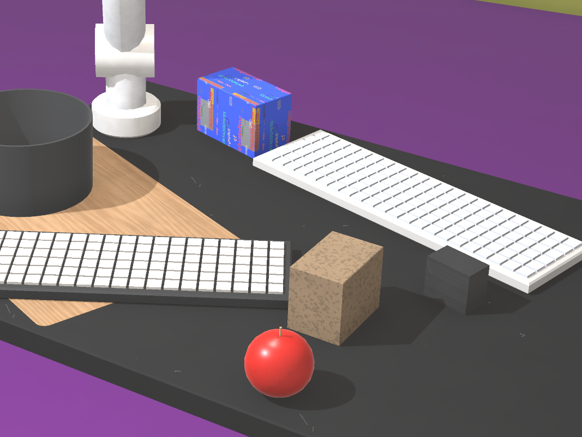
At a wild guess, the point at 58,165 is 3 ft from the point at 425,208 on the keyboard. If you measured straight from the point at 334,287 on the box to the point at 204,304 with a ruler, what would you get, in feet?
As the crow flies, the point at 334,287 on the box to the point at 204,304 is 0.5 ft.
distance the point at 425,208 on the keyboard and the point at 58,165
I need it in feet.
In the real scene, the point at 425,208 on the keyboard and the point at 58,165 are separated by 1.5 ft, point to point.
